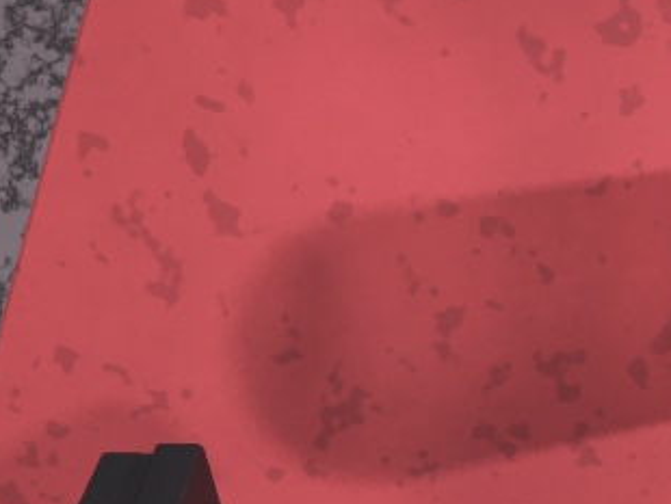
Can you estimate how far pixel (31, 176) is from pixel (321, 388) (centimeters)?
109.9 centimeters

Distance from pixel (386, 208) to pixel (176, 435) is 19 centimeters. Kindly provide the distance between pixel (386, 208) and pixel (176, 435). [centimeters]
19 centimeters

